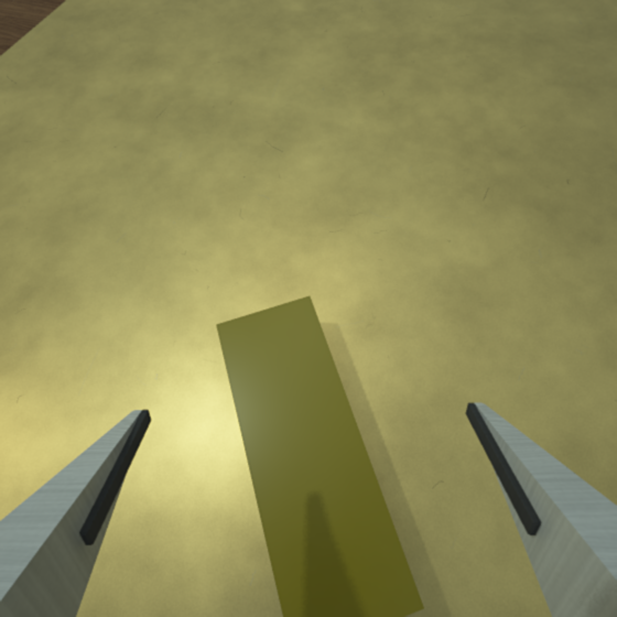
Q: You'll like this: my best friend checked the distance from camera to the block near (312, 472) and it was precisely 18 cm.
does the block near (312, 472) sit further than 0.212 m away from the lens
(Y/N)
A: N
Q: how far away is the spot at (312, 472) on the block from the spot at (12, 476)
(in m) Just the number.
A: 0.185
